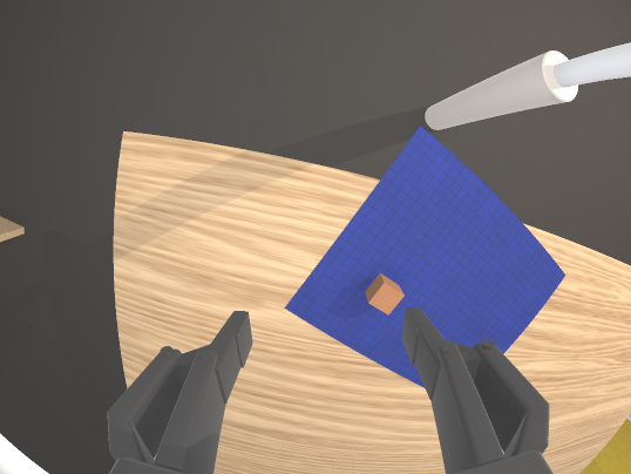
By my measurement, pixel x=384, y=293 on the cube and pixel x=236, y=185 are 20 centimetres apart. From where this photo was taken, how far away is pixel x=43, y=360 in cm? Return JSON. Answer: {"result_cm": 105.1}
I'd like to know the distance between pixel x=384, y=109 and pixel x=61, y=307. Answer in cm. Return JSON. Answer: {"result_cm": 146.2}
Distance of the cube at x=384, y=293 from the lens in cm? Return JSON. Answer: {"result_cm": 31.2}
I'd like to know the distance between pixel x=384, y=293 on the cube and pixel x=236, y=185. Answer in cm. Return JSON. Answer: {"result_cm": 20}
